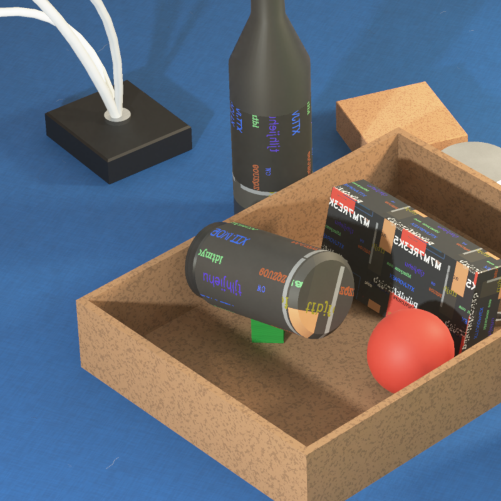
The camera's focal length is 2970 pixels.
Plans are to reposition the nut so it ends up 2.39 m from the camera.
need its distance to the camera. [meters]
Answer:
Approx. 2.72 m.
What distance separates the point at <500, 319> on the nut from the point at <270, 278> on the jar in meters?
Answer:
Approx. 0.24 m.
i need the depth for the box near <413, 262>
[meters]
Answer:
Approx. 2.67 m.
